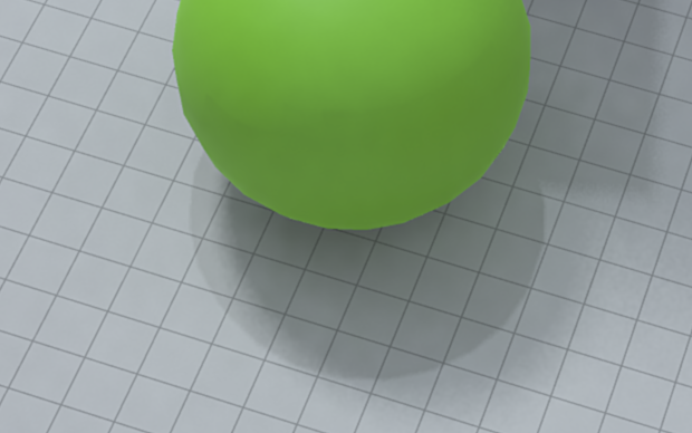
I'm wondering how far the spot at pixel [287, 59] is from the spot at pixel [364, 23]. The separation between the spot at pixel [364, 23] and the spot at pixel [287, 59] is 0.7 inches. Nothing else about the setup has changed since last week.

0.7 inches

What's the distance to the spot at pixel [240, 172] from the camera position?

18.3 inches

